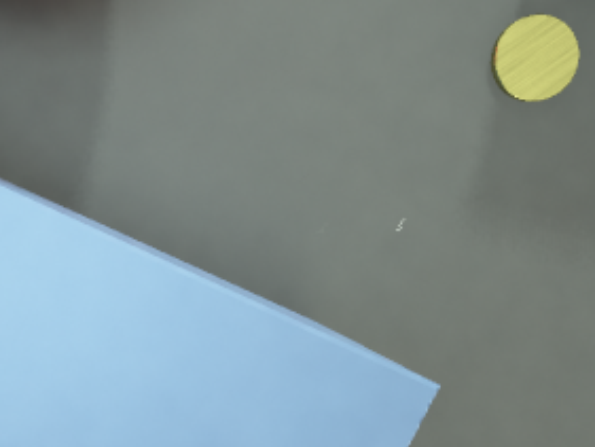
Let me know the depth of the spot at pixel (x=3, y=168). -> Approximately 0.16 m
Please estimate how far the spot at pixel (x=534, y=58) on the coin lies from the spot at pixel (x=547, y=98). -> Approximately 0.01 m
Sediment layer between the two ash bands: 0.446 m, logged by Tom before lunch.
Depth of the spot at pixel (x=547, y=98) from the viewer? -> Approximately 0.195 m
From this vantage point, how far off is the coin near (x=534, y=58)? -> Approximately 0.194 m
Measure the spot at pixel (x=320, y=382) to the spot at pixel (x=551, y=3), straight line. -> Approximately 0.117 m
